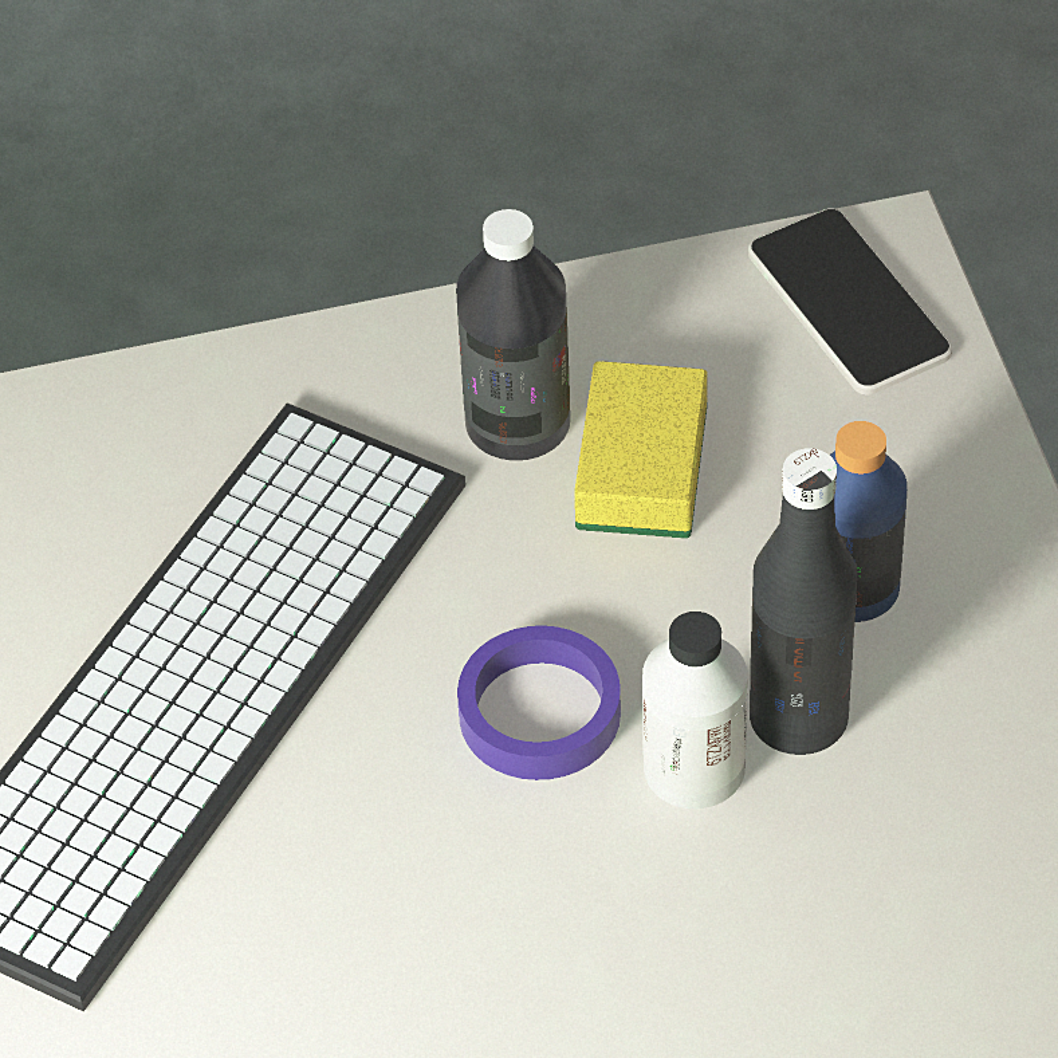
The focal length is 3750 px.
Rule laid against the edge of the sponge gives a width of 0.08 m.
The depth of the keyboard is 2.42 m.
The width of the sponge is 0.08 m.
